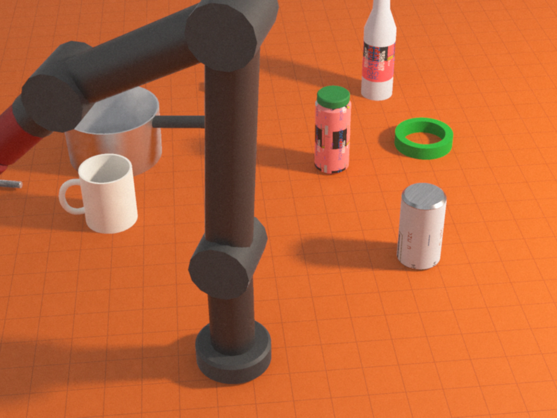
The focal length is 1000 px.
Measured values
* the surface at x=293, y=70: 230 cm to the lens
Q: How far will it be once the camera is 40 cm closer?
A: 190 cm
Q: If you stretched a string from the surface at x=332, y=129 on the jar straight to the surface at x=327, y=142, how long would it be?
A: Around 3 cm
